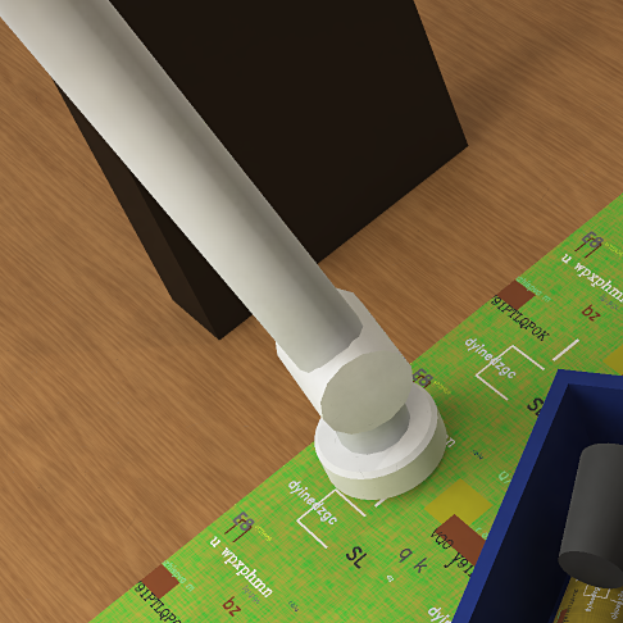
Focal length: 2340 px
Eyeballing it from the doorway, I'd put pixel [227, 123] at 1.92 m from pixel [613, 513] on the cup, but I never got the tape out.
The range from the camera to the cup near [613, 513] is 1.59 m.
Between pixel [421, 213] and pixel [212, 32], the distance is 0.42 m.
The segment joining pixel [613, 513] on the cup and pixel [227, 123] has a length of 1.24 m.
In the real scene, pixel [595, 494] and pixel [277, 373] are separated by 1.26 m, point to point.
